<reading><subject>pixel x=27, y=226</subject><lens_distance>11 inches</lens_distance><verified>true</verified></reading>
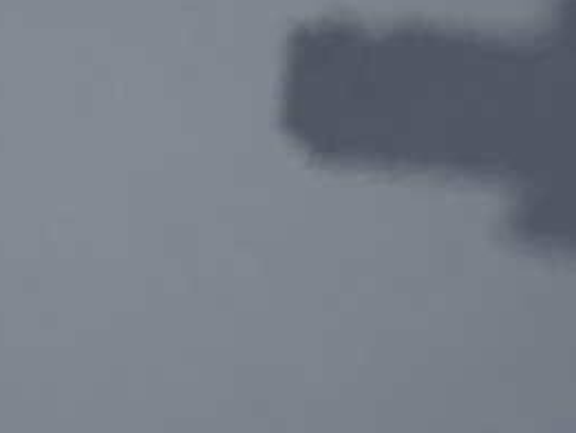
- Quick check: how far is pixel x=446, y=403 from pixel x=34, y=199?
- 5 inches
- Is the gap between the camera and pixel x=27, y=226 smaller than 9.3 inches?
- no
